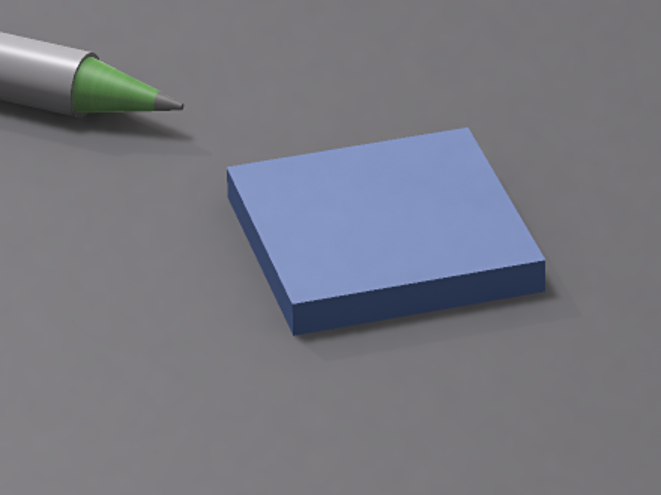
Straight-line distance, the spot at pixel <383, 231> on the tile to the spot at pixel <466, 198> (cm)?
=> around 2.3 cm
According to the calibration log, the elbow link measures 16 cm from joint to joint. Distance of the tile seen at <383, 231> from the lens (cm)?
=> around 84.5 cm
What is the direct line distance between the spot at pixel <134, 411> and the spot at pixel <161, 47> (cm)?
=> around 14.9 cm
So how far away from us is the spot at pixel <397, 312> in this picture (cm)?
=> around 83.1 cm
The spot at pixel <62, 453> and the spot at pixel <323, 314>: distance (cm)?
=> around 6.9 cm
